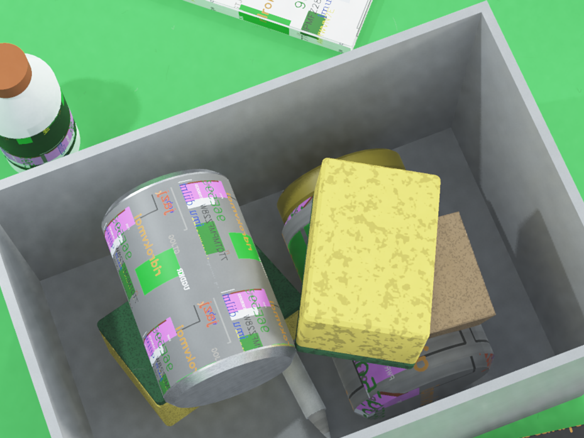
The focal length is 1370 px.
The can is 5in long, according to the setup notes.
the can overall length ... 5in
